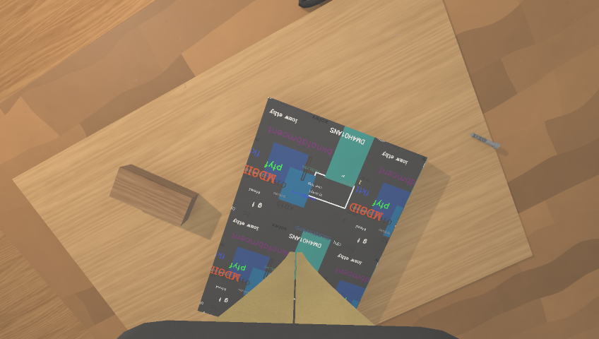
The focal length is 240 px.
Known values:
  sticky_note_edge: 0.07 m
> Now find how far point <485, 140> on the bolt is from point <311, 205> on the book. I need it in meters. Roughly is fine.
about 0.19 m
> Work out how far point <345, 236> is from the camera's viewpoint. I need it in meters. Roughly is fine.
about 0.25 m
